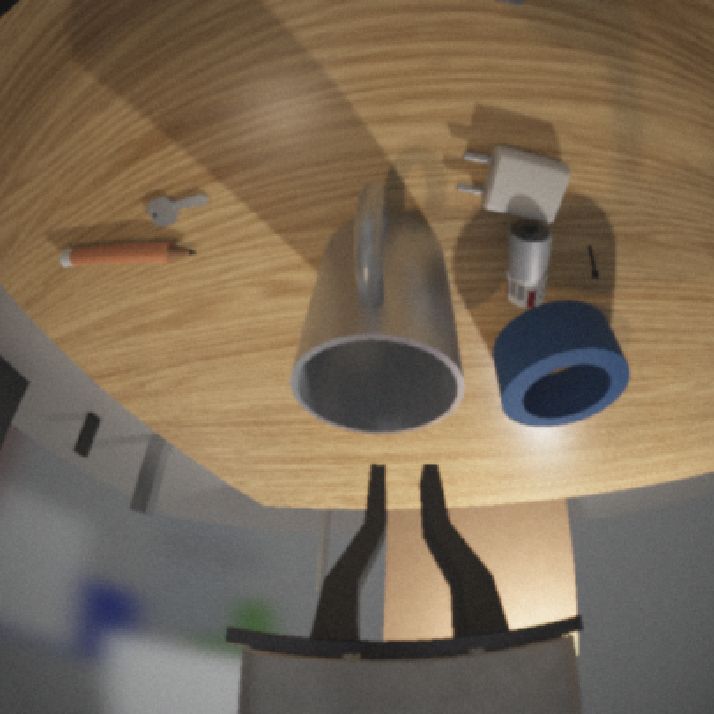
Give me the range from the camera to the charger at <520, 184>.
0.147 m
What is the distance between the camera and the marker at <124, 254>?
0.196 m
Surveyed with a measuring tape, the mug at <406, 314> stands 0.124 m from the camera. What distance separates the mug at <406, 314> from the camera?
0.124 m
